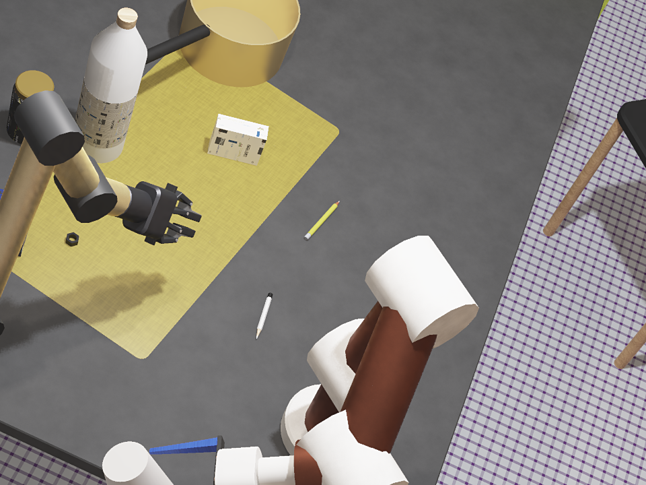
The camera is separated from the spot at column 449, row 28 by 2.9 m.
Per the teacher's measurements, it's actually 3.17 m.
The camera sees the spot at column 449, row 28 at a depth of 3.17 m.
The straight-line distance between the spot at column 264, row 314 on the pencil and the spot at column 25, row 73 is 0.59 m.
